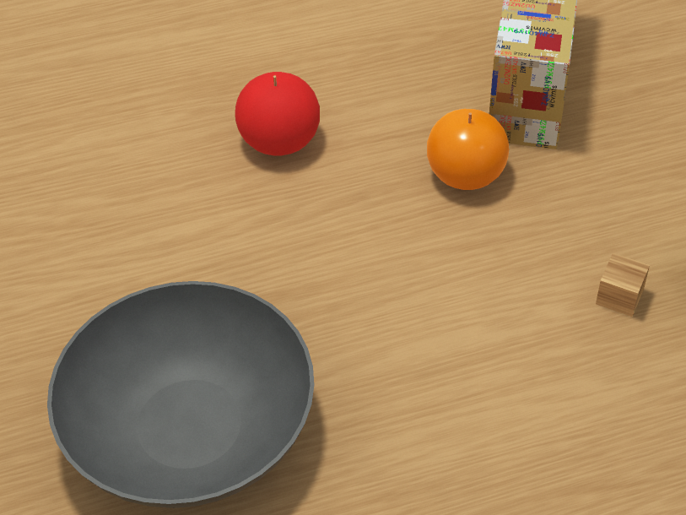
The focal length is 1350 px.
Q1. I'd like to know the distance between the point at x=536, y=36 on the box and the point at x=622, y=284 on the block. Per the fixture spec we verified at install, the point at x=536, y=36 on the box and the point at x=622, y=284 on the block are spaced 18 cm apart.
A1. 18 cm

